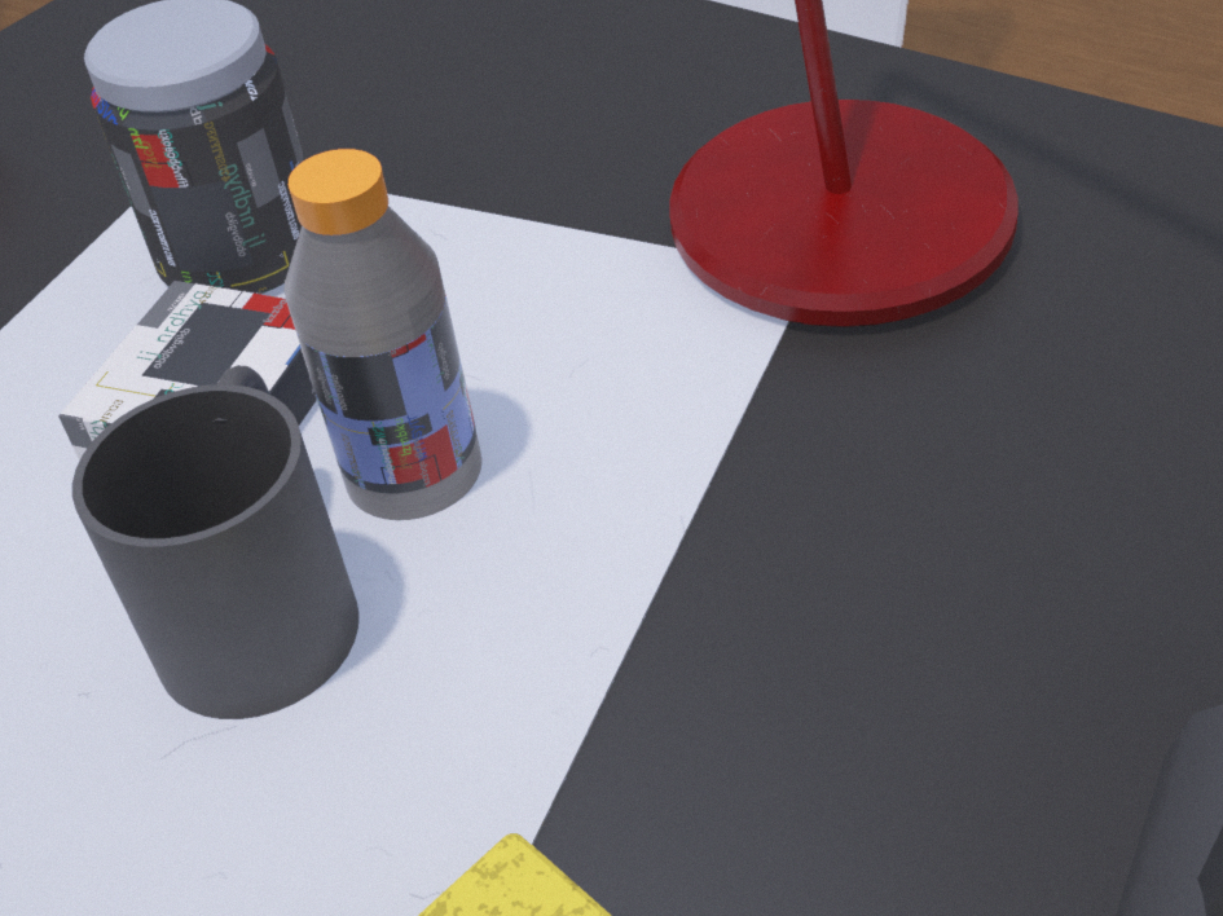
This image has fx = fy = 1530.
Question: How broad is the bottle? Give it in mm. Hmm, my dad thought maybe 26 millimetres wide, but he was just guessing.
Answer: 51 millimetres

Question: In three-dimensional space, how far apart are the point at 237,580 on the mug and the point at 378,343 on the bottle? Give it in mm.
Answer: 92 millimetres

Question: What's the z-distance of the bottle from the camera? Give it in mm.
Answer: 516 millimetres

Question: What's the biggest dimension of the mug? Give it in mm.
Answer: 110 millimetres

